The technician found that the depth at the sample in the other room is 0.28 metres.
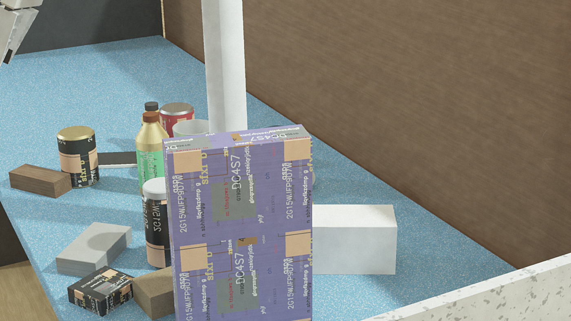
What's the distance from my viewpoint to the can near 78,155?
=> 1.67 metres.
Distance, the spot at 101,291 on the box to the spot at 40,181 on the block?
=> 0.45 metres.
